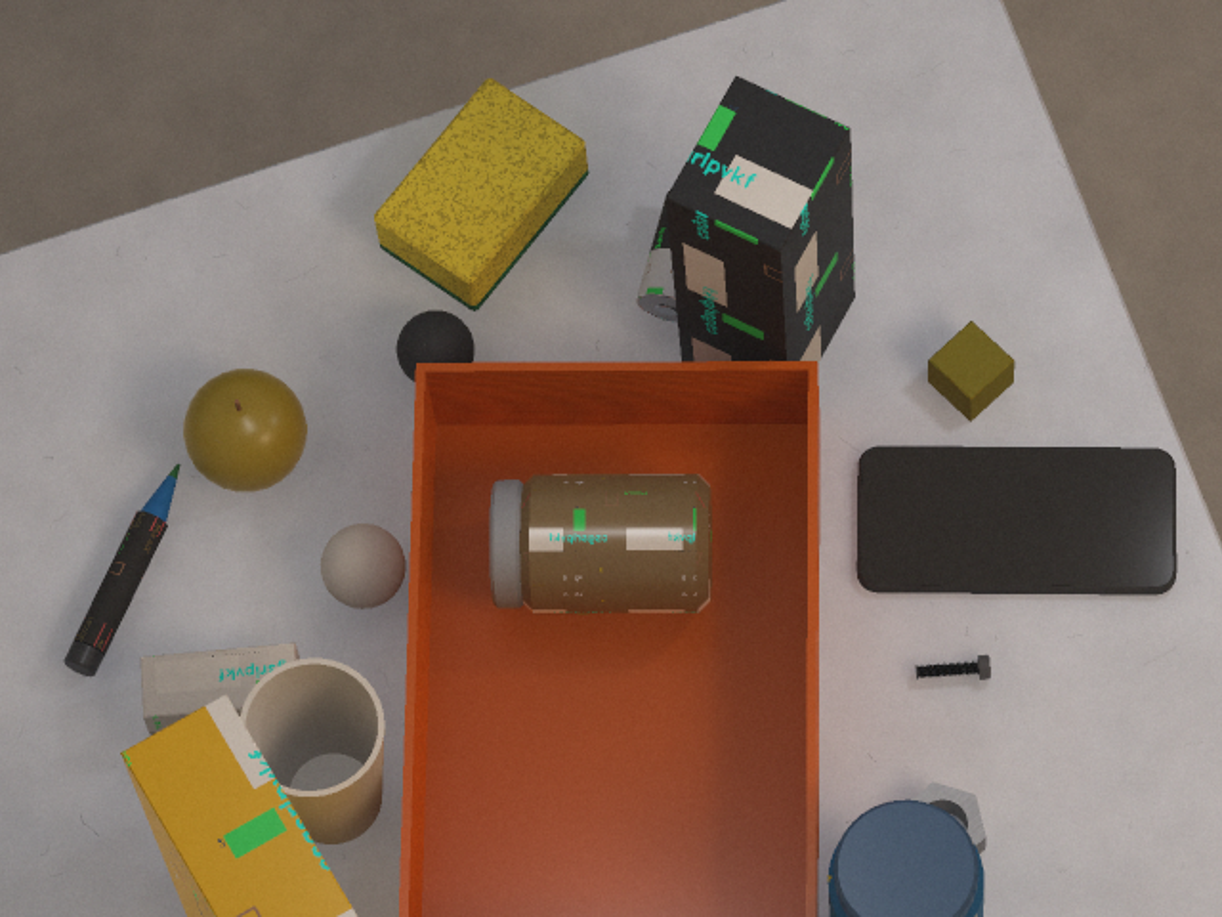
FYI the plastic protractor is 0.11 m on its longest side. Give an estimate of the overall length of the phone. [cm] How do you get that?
Depth ≈ 285.1 cm
Edge pixels: (858, 519), (1175, 519)
Apparent size = 1175 − 858 = 317 px
Focal length ≈ 5670 px
True size = depth × apparent size ÷ focal length = 285.1 × 317 ÷ 5670 = 15.9 cm
